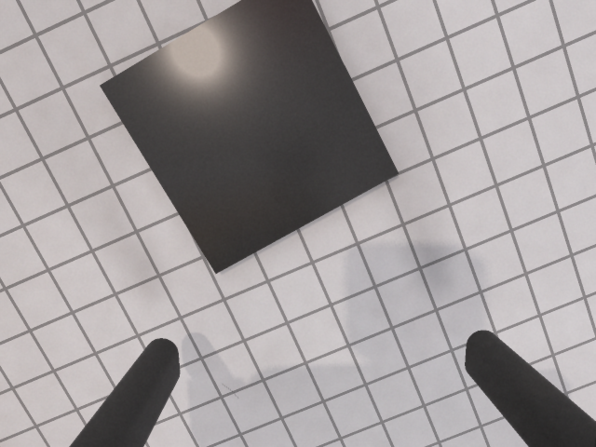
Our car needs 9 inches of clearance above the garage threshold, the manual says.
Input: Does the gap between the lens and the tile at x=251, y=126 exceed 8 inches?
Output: No.
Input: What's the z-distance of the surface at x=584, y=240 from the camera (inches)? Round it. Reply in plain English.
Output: The camera is separated from the surface at x=584, y=240 by 6 inches.
